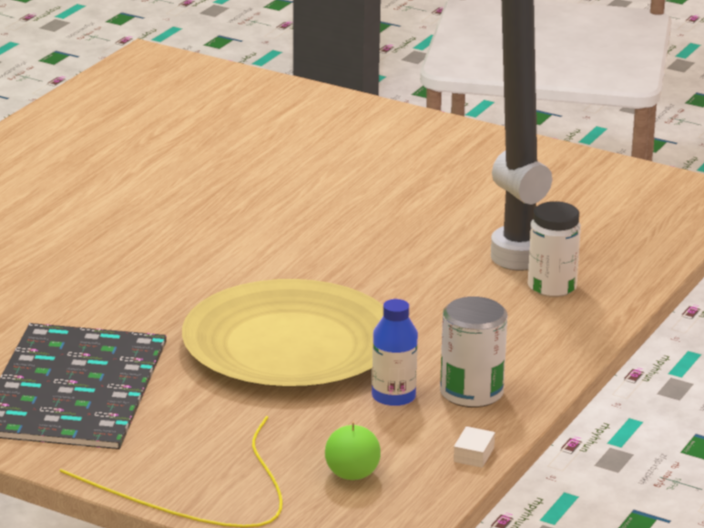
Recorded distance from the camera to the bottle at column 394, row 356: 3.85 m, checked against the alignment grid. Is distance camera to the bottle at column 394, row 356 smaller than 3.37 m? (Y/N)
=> N
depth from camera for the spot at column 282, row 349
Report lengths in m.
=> 4.03 m
